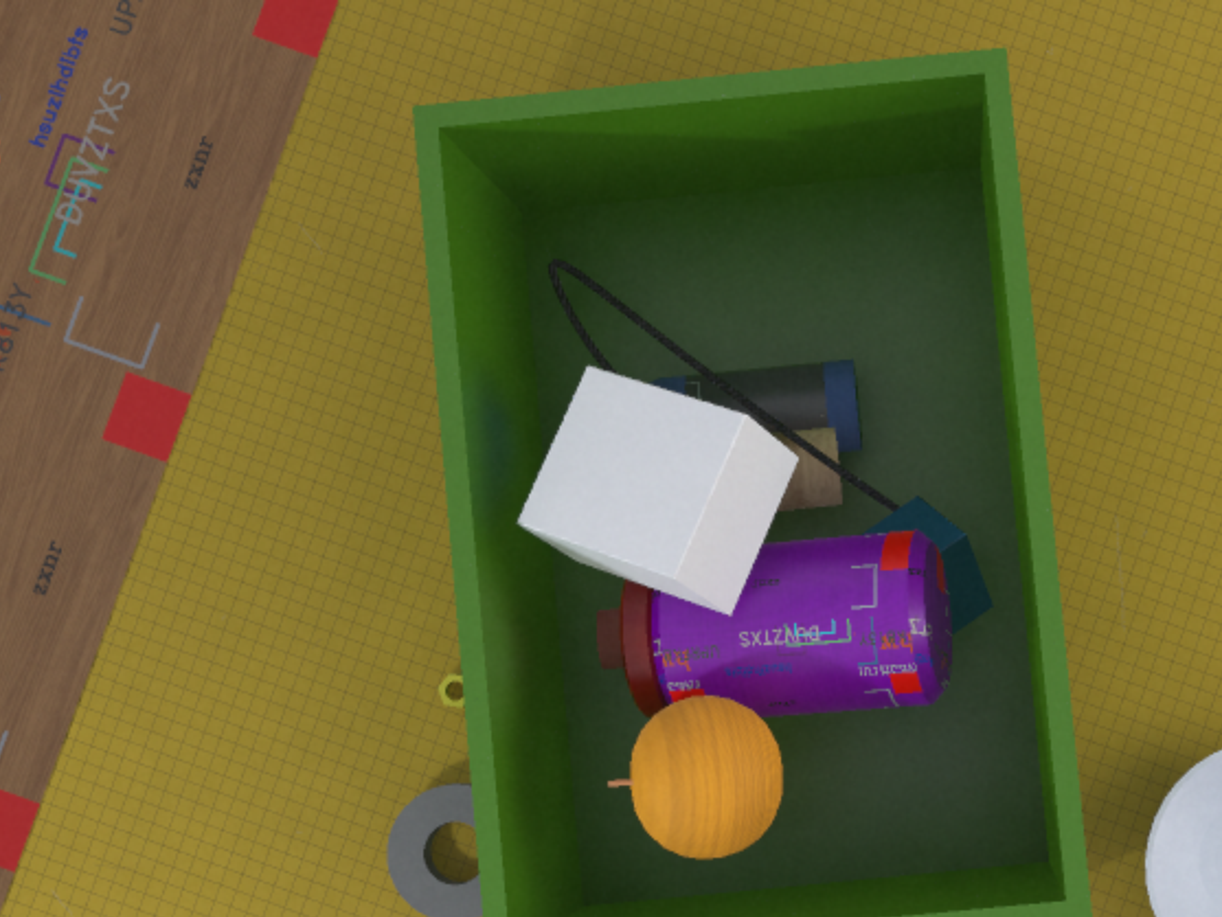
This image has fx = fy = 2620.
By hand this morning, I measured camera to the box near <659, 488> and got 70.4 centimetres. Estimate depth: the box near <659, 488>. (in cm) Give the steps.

Depth: about 70.4 cm (from the question)
Answer: 70.4 cm
